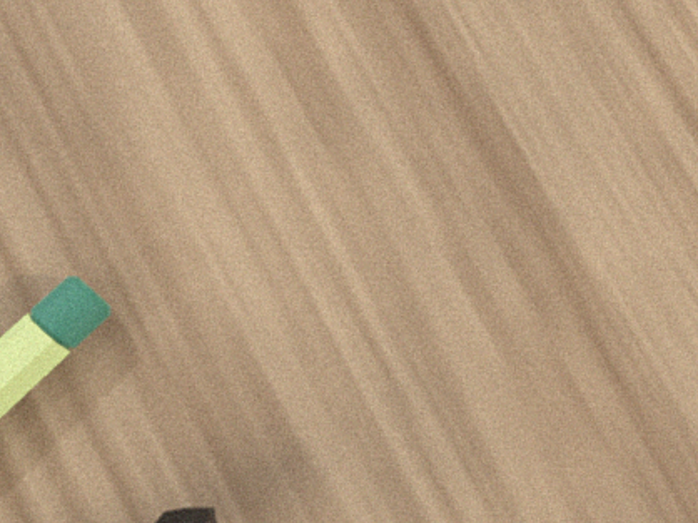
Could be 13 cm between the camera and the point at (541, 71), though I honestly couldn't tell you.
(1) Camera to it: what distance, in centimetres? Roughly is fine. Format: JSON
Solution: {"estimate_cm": 16}
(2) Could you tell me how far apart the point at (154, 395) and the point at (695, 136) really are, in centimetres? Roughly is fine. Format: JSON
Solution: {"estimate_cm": 13}
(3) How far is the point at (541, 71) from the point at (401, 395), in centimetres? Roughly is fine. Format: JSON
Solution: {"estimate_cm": 8}
